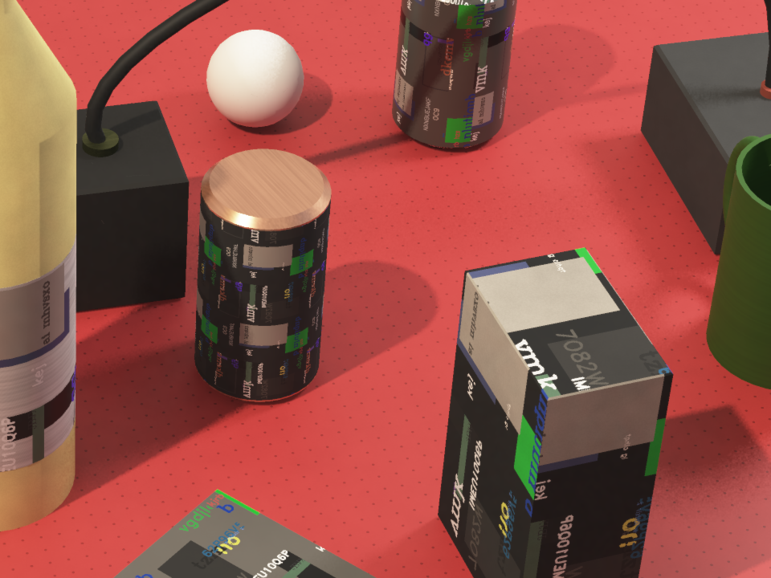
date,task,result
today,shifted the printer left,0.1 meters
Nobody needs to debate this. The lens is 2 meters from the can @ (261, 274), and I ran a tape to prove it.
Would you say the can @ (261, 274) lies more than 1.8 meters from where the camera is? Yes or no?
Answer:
Yes.
